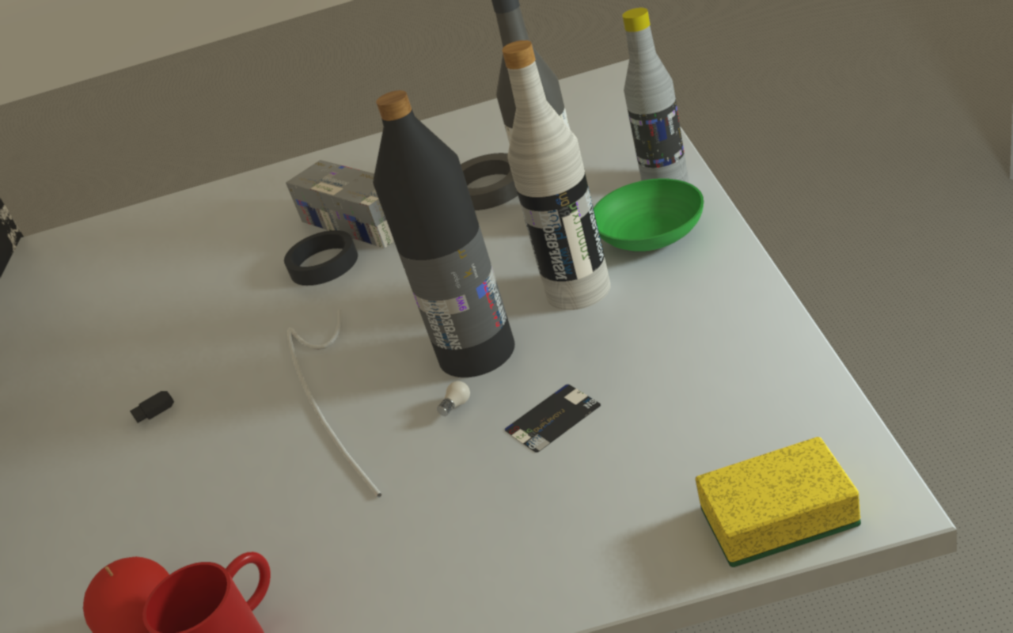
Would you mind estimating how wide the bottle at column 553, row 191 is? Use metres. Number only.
0.075
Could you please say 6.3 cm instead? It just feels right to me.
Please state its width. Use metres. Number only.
0.075
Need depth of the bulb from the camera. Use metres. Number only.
1.07
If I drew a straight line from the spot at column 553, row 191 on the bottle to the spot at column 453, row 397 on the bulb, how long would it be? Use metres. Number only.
0.237
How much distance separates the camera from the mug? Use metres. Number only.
0.9
